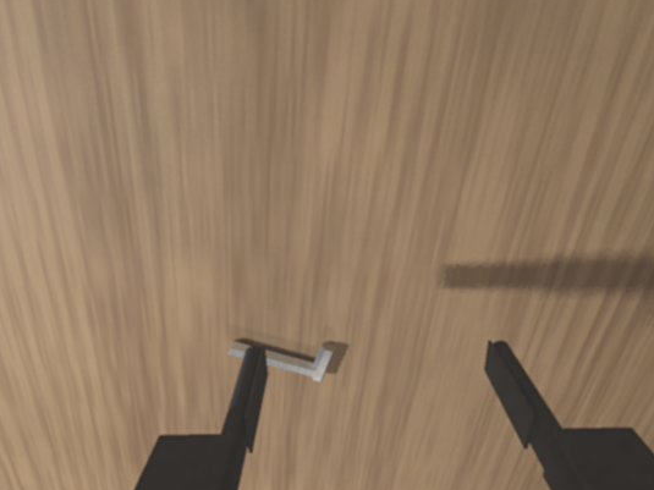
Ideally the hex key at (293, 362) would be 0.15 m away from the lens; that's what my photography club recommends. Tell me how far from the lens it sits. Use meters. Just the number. 0.168
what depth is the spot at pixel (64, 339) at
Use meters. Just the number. 0.169
